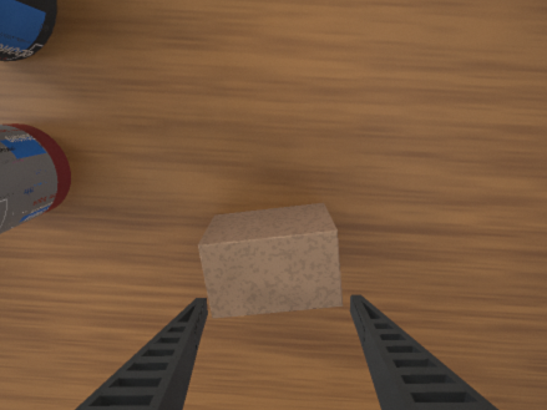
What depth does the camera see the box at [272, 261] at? Maybe 7.3 in.
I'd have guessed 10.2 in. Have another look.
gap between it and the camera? Roughly 7.3 in.
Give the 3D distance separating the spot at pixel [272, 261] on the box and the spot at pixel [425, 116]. About 5.4 in.
